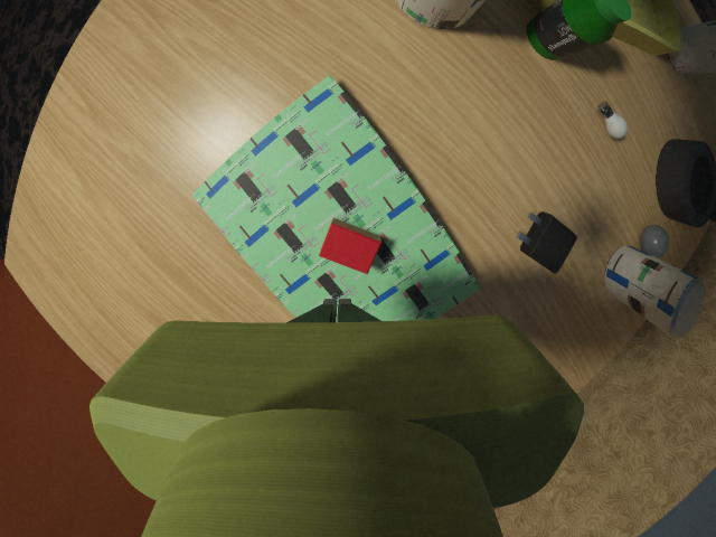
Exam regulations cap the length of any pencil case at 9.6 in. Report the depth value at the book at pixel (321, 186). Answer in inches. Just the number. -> 9.8
